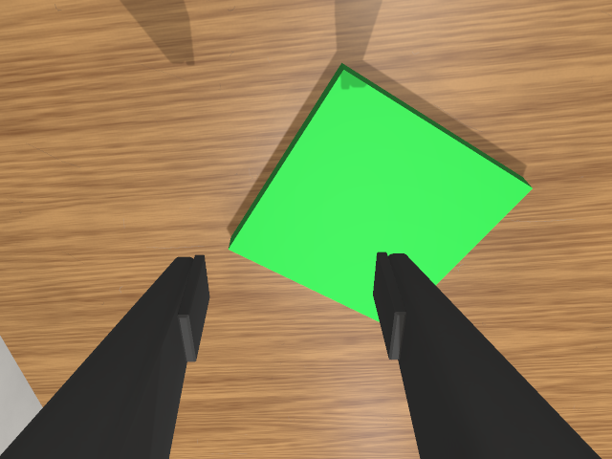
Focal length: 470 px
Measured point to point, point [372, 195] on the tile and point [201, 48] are 3 inches apart.
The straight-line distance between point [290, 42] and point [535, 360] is 8 inches.
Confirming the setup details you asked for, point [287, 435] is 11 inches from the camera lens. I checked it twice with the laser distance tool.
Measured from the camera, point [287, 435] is 11 inches away.
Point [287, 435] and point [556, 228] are 7 inches apart.
